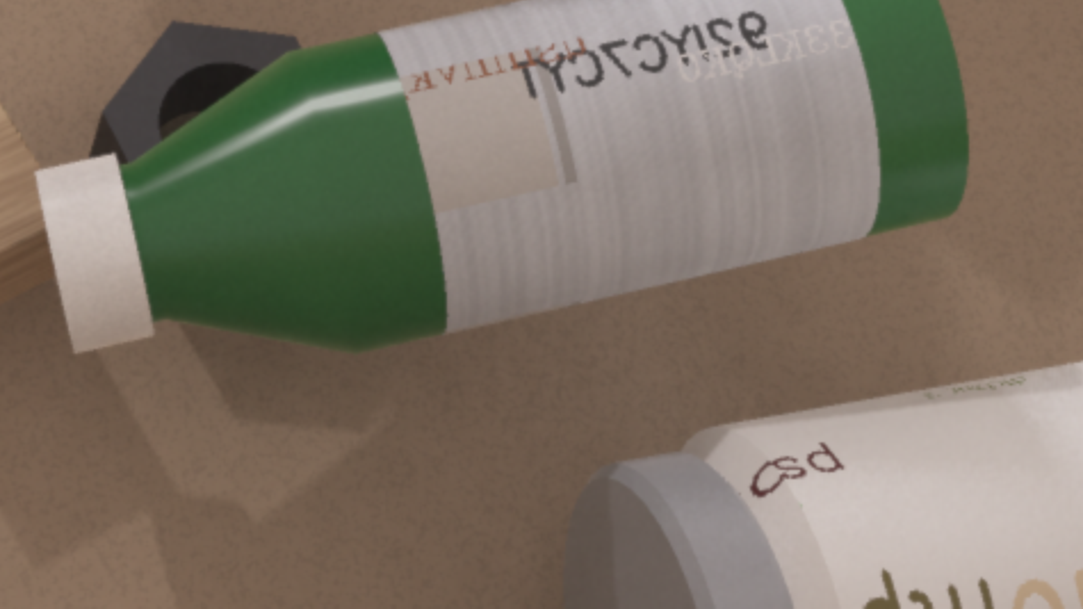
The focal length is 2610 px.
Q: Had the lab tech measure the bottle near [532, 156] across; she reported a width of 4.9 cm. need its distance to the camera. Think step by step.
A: True size ≈ 4.9 cm (as stated)
Endpoints: (472, 12), (539, 311)
Size in pixels = √((539 − 472)² + (311 − 12)²) = 306 px
Depth = focal length × true size ÷ size in pixels = 2610 × 4.9 ÷ 306 = 41.8 cm
